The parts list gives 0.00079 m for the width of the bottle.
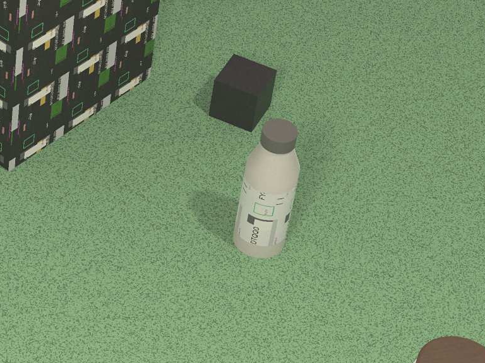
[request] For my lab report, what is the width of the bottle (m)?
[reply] I think there's been a mix-up: it looks like 0.04 m, not 0.00079 m.
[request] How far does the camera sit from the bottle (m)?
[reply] 1.68 m
